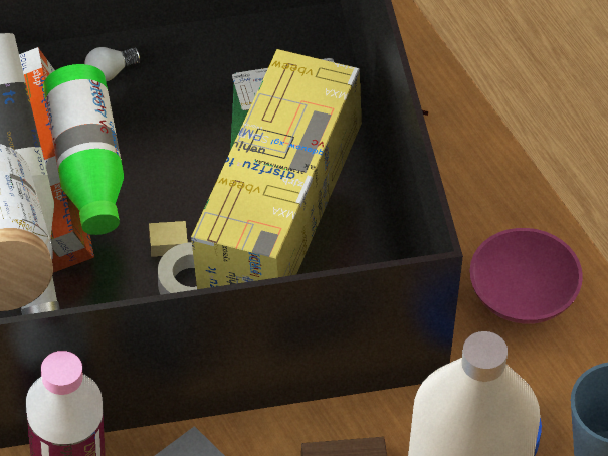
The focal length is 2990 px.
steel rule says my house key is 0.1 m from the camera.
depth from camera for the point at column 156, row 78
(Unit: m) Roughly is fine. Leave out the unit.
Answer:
2.5
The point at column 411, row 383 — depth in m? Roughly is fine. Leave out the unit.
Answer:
2.4
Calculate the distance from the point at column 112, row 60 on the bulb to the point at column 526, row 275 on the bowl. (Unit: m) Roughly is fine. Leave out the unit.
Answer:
0.4
